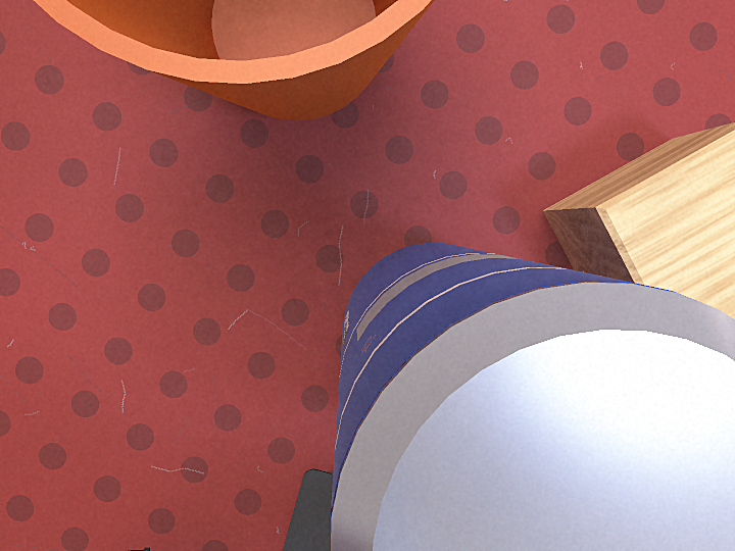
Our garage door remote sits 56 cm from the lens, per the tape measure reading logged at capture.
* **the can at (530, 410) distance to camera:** 5.9 cm
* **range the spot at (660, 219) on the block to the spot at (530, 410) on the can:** 10.8 cm
